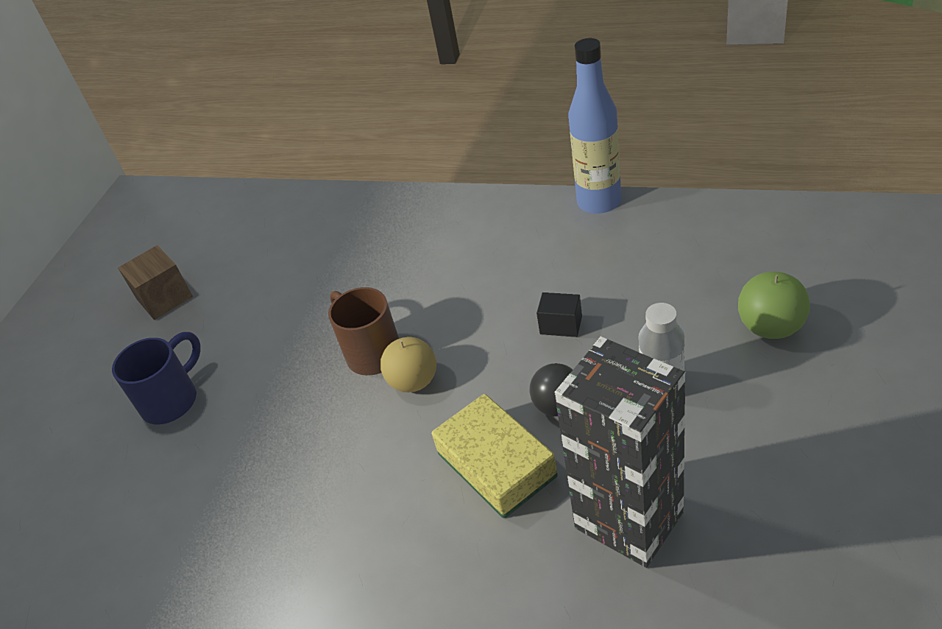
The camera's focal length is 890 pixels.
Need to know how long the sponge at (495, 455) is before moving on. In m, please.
0.118
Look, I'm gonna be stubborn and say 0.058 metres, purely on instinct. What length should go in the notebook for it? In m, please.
0.118
